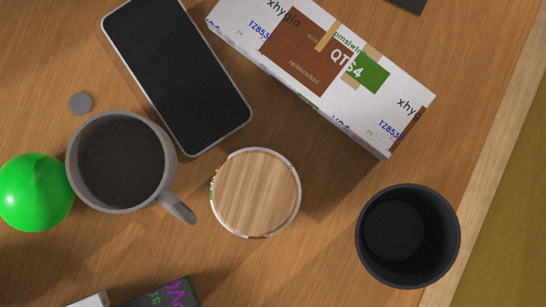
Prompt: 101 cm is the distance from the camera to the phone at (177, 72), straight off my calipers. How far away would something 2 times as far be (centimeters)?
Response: 202

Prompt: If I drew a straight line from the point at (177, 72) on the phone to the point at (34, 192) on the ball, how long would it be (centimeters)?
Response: 15.5

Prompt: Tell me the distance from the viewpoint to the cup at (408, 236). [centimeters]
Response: 101.1

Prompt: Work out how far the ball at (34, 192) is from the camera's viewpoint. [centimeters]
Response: 95.2

